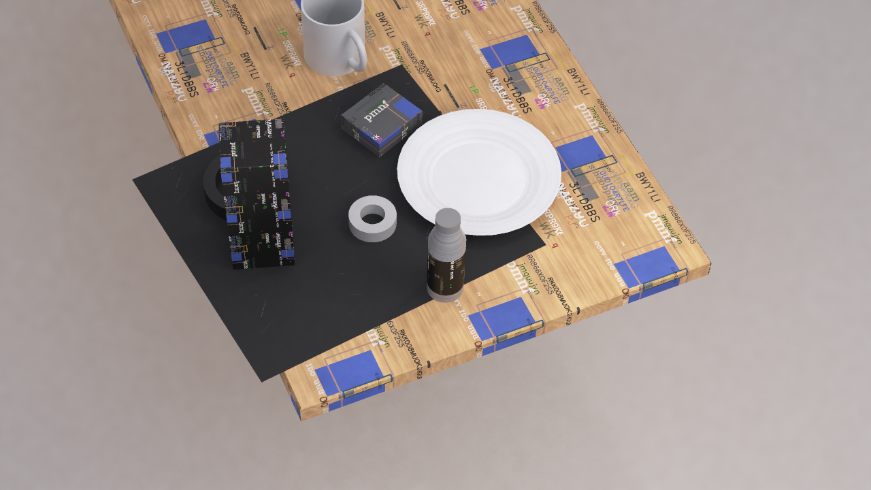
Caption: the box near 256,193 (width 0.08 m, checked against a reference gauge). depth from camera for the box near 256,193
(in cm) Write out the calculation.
Physical size = 8.0 cm (from the question)
Opposite edges: (224, 196), (289, 191)
Apparent size = sqrt((289 - 224)**2 + (196 - 191)**2) = 65 px
Focal length ~ 1700 px
Distance = focal length * physical size / apparent size = 1700 * 8.0 / 65 = 209.2 cm
